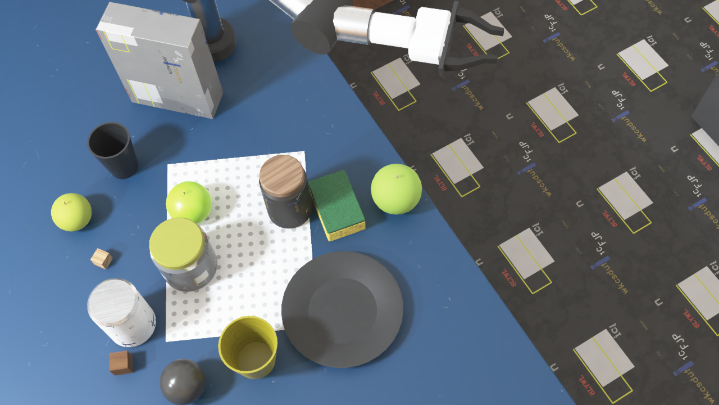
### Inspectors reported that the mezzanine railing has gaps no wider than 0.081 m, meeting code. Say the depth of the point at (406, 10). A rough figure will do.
2.3 m.

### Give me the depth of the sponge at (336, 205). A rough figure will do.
1.3 m.

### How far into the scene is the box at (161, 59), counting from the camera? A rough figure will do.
1.3 m.

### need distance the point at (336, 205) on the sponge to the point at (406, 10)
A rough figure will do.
1.1 m.

